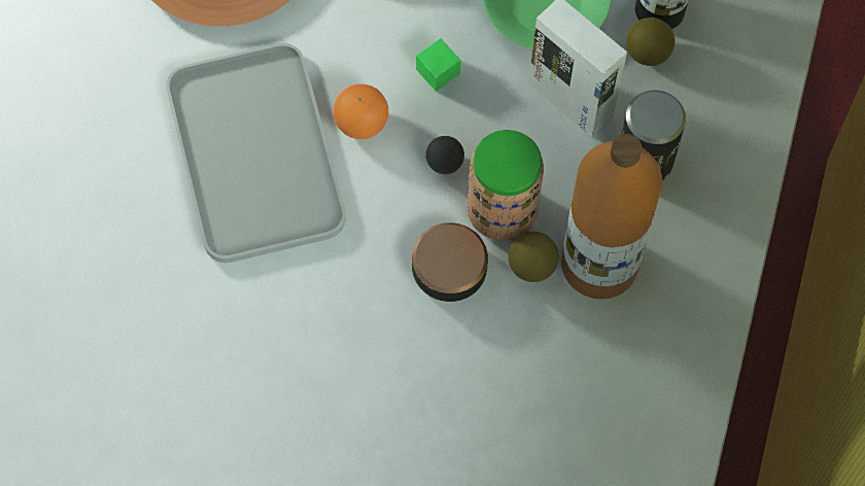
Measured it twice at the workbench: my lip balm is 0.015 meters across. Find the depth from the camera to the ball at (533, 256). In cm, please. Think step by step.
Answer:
Actual size: about 5.6 cm
Opposite edges: (508, 256), (558, 256)
Apparent size = 558 - 508 = 50 px
Focal length: about 2140 px
Depth = focal length * actual size / apparent size = 2140 * 5.6 / 50 = 239.7 cm
